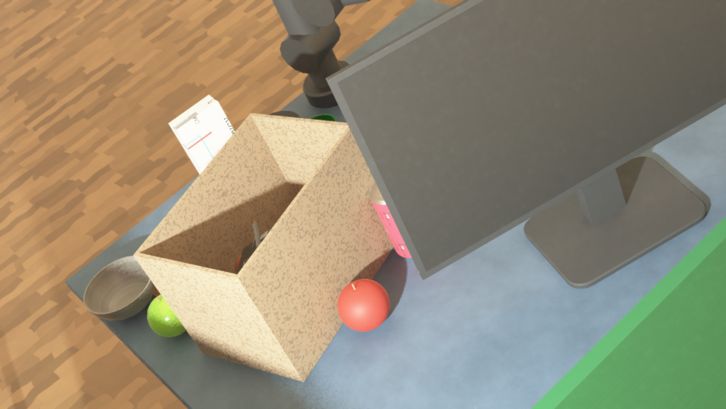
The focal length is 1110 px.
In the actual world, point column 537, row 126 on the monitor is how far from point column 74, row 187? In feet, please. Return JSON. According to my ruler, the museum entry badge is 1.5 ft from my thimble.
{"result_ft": 8.8}
